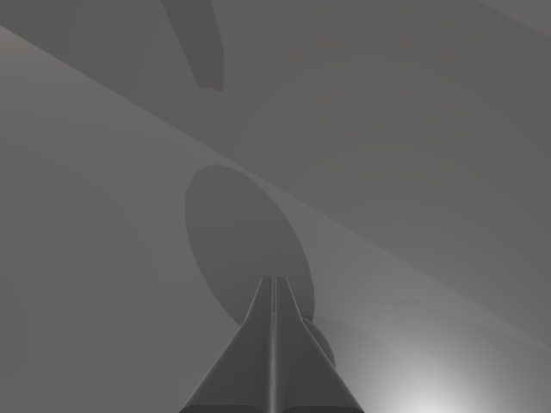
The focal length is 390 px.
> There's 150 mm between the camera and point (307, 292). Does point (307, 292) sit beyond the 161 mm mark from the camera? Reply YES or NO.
NO
